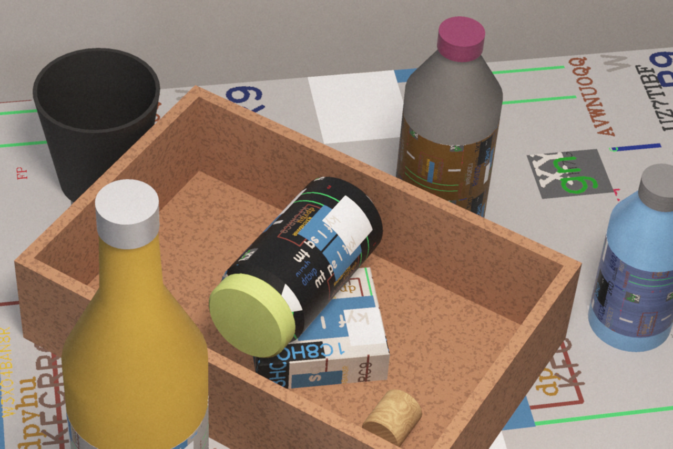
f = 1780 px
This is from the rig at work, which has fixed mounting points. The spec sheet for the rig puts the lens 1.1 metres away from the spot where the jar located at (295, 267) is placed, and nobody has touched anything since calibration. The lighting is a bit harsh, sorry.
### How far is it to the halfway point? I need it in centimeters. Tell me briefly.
That comes to 55 cm.

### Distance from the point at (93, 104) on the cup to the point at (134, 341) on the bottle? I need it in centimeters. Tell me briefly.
It comes to 41.3 cm.

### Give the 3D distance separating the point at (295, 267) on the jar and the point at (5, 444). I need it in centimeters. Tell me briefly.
I get 21.1 cm.

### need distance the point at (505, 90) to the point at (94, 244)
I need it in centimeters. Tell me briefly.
35.8 cm

